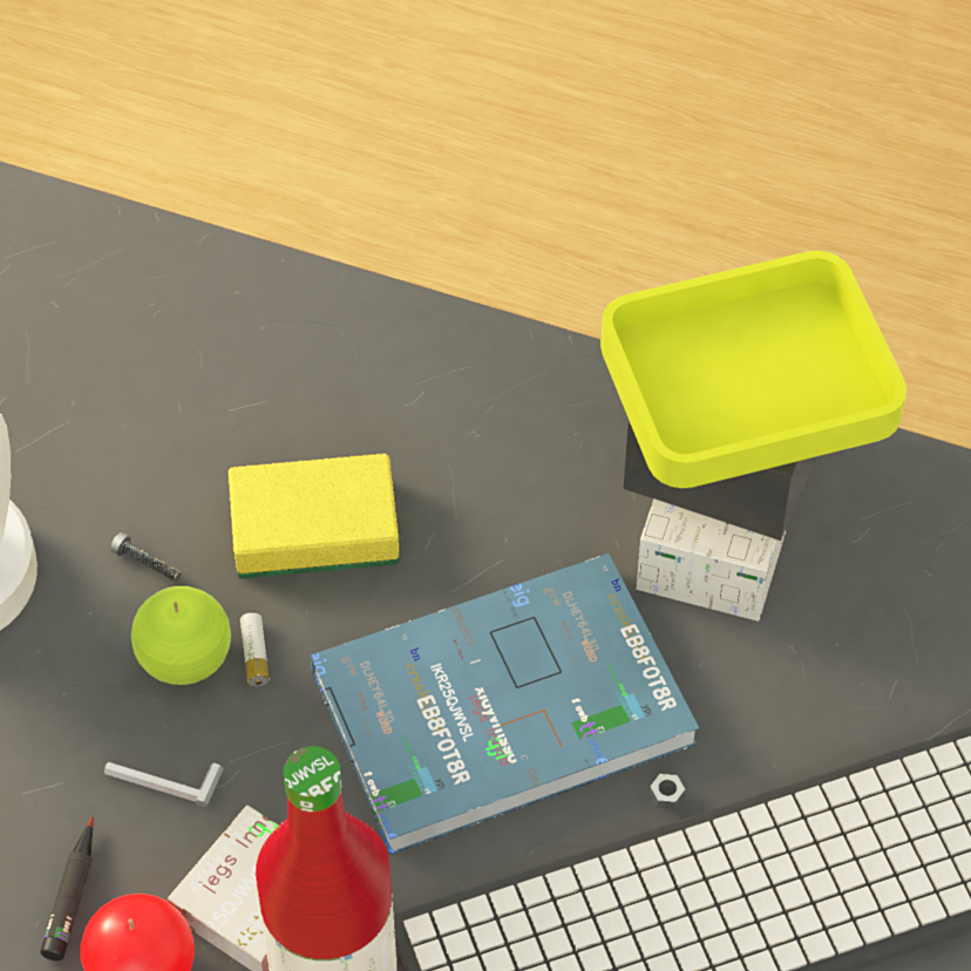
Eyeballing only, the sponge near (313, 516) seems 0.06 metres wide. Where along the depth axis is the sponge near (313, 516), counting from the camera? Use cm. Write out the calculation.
True size: about 7.8 cm
Edge pixels: (308, 461), (318, 571)
Size in the image = sqrt((318 - 308)^2 + (571 - 461)^2) = 110 px
Focal length: about 2710 px
Distance from the camera = focal length * true size / size in the image = 2710 * 7.8 / 110 = 192.2 cm
